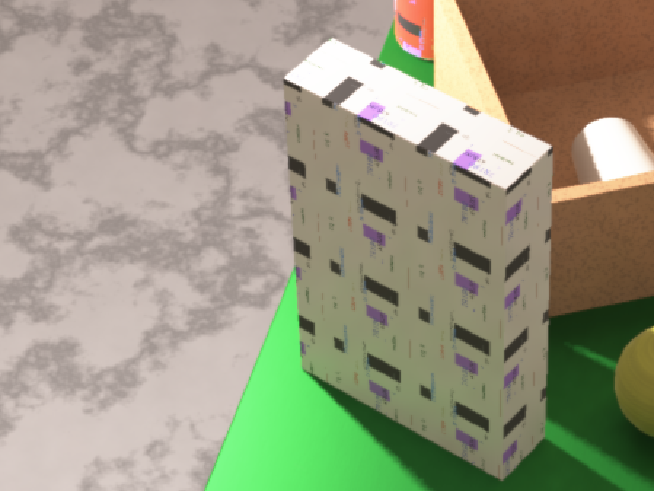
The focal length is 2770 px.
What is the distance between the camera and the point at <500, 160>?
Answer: Around 6 ft.
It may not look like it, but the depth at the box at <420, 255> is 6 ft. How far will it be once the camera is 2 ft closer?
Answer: It works out to 4 ft.
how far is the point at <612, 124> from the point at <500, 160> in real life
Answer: 1 ft
